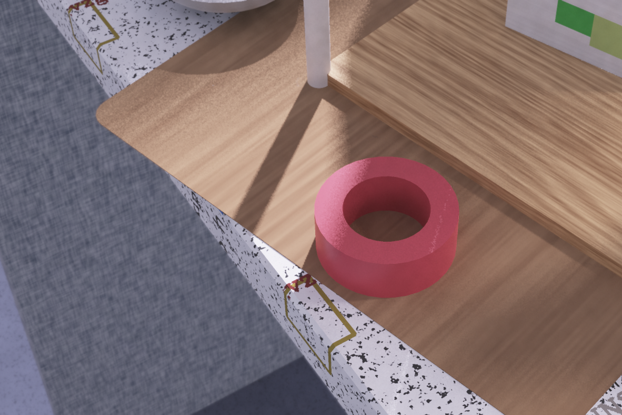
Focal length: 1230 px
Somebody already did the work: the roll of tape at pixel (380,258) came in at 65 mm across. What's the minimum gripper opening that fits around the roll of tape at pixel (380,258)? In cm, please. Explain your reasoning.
True size = 6.5 cm (given)
Answer: 6.5 cm
